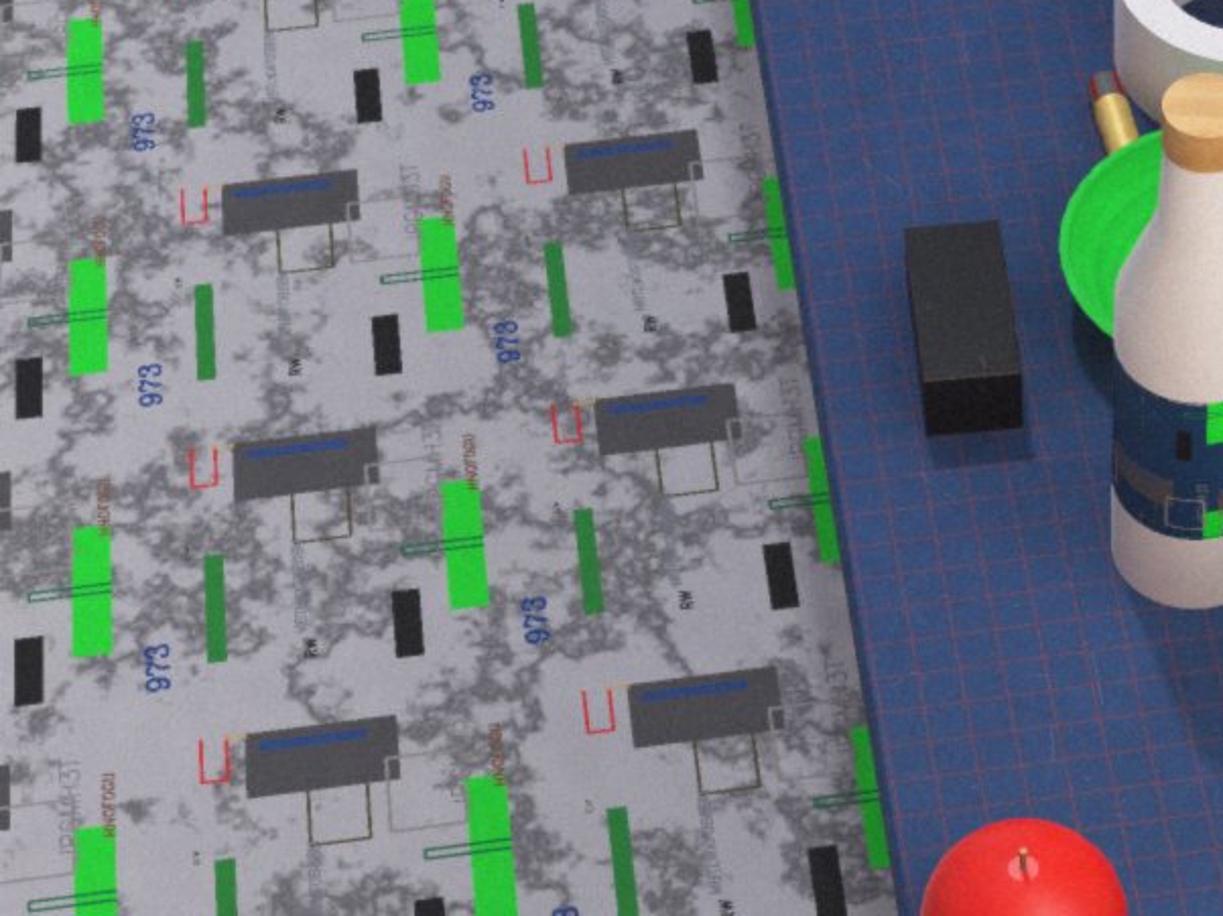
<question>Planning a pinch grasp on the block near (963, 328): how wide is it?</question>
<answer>Around 4cm.</answer>
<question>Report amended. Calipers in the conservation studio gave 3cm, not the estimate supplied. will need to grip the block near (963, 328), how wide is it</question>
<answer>3cm.</answer>
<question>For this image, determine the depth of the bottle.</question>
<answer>Around 115cm.</answer>
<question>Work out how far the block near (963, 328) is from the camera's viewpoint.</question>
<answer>Around 126cm.</answer>
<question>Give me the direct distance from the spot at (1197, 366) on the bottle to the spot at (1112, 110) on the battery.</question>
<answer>Around 21cm.</answer>
